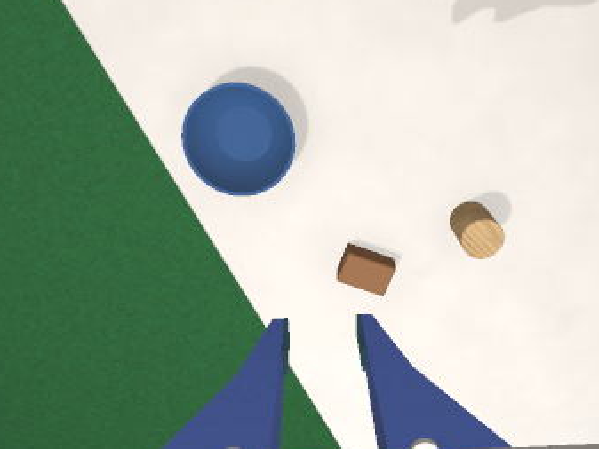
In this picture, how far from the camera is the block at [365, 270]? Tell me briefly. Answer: Along the camera's viewing axis, the block at [365, 270] is 47 cm out.
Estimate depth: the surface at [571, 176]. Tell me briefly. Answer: The surface at [571, 176] has a depth from the camera of 45.5 cm.
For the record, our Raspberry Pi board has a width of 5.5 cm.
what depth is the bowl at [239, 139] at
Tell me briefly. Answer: The bowl at [239, 139] sits 45.8 cm from the camera.
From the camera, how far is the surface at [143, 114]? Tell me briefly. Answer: The distance between the lens and the surface at [143, 114] is 46 cm.
